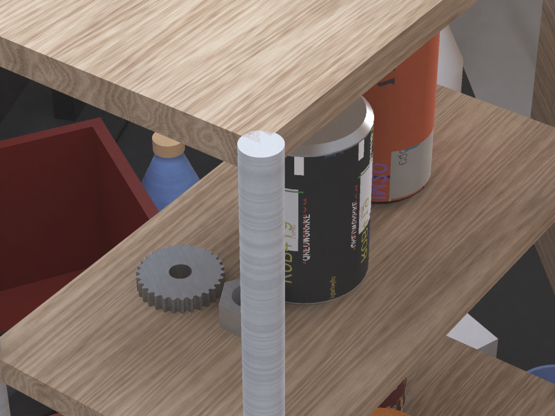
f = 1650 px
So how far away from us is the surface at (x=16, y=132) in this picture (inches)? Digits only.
72.3
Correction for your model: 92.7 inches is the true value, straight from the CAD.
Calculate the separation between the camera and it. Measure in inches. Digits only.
92.7
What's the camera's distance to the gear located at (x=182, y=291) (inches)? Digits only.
46.6
